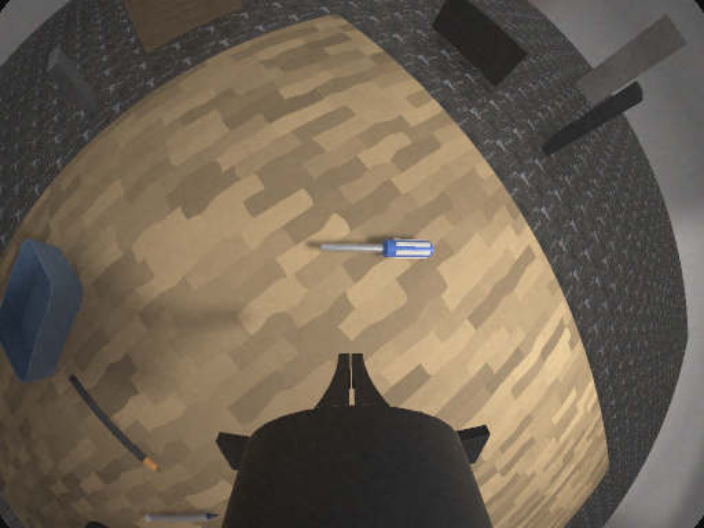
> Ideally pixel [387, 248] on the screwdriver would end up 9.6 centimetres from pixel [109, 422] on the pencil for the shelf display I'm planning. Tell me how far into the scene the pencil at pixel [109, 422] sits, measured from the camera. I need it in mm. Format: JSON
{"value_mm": 144}
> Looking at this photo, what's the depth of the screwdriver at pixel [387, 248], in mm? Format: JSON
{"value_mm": 205}
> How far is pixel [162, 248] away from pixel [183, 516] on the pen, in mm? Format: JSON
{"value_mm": 265}
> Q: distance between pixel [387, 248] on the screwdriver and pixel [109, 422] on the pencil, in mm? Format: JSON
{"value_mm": 303}
